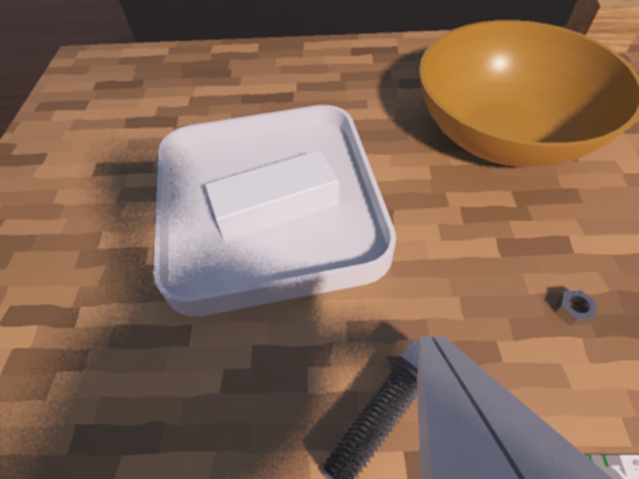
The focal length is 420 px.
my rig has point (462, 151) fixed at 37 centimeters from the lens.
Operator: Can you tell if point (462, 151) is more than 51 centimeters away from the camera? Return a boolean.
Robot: False
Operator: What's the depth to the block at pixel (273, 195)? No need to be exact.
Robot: About 31 centimeters.
